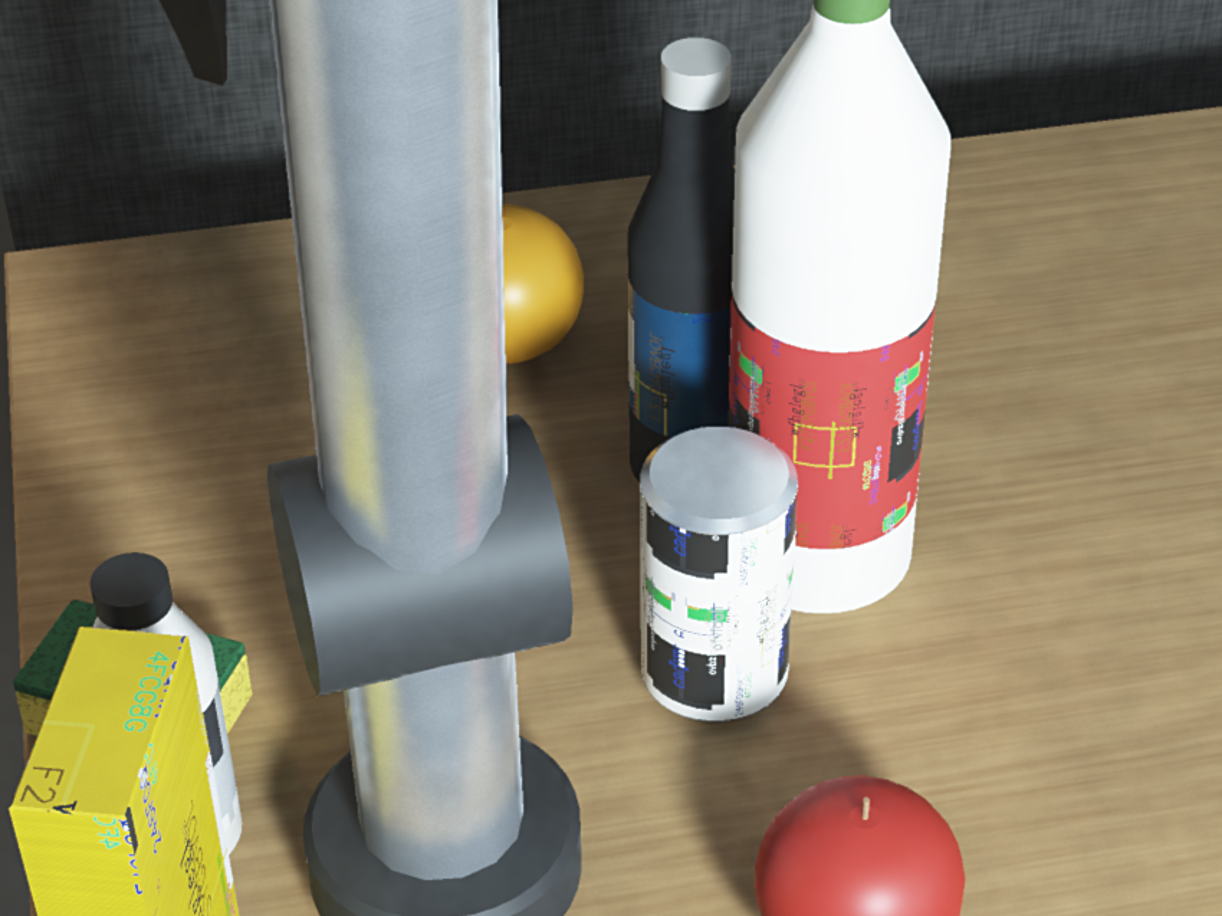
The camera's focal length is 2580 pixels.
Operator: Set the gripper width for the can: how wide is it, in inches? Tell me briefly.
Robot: Maybe 2.5 in.
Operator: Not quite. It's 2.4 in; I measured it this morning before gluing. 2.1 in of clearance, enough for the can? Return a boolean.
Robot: false
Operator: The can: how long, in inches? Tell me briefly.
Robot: 5 in.
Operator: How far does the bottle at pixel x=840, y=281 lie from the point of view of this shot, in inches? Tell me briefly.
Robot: 39.5 in.
